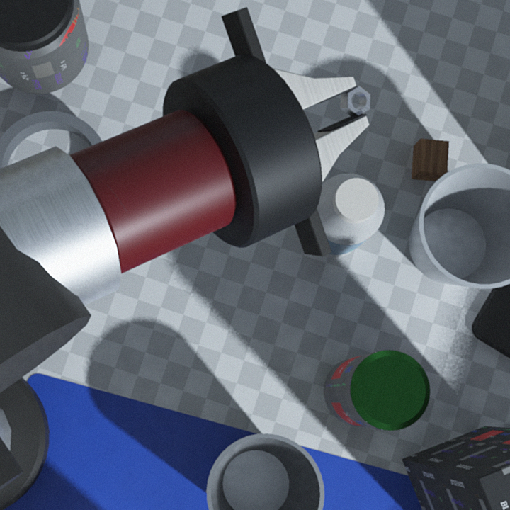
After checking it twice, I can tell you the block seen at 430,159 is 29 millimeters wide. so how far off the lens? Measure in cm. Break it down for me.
Real size ≈ 2.9 cm (given)
Opposite edges: (413, 158), (447, 161)
Size in pixels = √((447 - 413)² + (161 - 158)²) = 34 px
Focal length ≈ 1070 px
Depth = focal length · real size / size in pixels = 1070 · 2.9 / 34 = 91.3 cm
